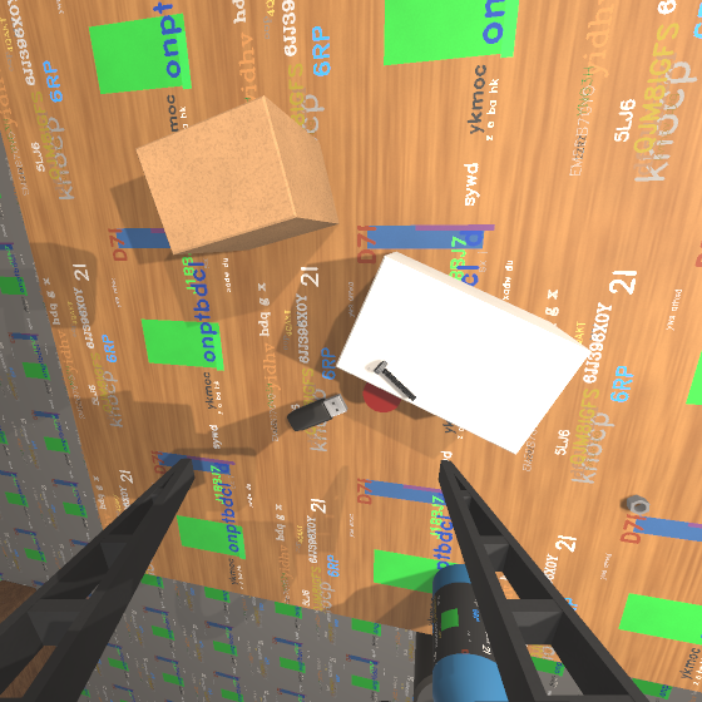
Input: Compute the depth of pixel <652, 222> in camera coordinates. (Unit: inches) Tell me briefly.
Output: Depth: 7 inches.
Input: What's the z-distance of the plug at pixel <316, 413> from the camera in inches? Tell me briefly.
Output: Roughly 9.5 inches.
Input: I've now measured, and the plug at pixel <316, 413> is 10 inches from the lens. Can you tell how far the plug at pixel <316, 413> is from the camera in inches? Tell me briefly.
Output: That's 10 inches.
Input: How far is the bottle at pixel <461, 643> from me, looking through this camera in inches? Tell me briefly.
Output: Depth: 8.8 inches.
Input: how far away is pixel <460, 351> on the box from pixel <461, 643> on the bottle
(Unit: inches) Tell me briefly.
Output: Straight line: 7.5 inches.
